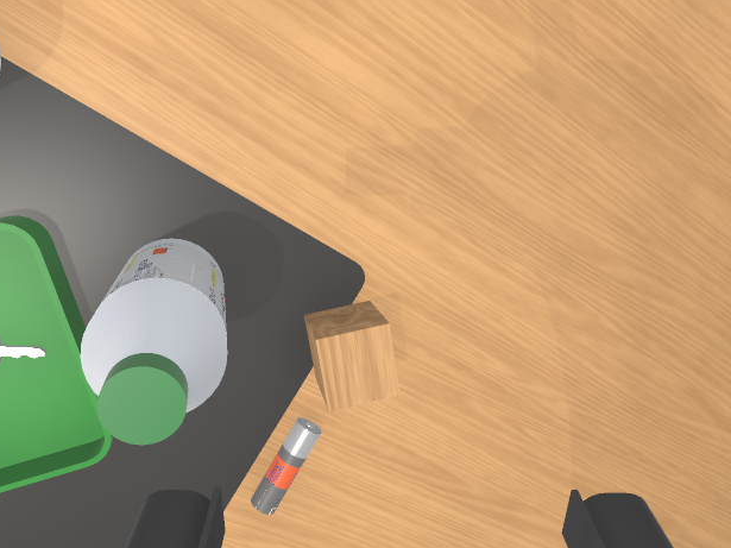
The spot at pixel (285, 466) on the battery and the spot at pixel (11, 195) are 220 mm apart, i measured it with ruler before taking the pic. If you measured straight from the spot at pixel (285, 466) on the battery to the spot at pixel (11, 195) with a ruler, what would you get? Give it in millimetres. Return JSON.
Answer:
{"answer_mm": 220}
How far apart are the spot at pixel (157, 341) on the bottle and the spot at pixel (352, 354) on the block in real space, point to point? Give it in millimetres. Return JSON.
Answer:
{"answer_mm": 135}
